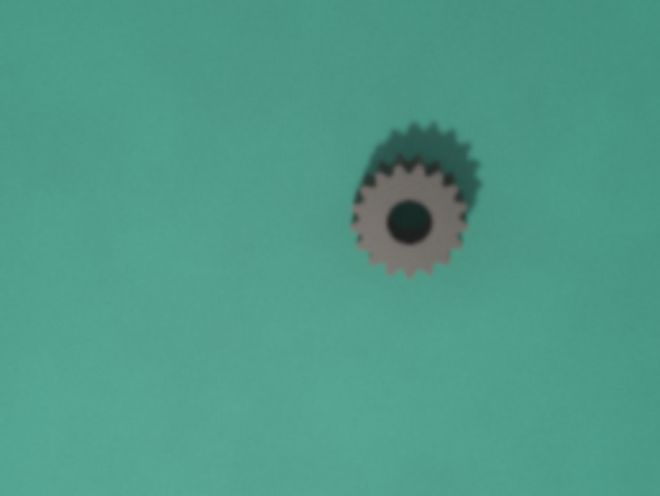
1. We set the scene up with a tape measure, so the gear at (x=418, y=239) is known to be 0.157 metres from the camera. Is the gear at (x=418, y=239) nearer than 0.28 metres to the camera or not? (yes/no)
Yes
